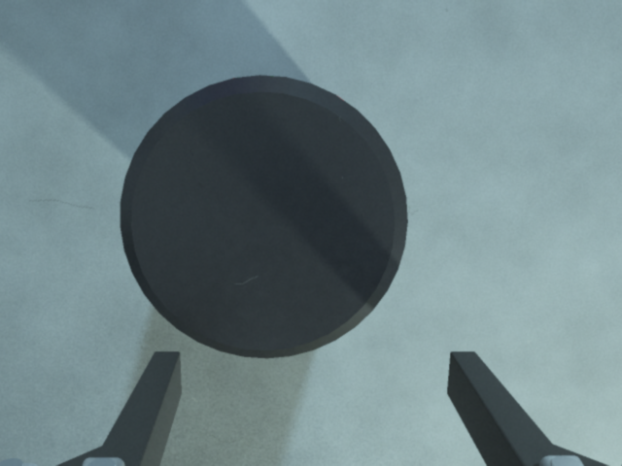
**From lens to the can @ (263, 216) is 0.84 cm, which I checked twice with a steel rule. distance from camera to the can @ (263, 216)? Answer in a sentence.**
That 0.84 cm doesn't fit this picture. I'd estimate 14.7 cm.

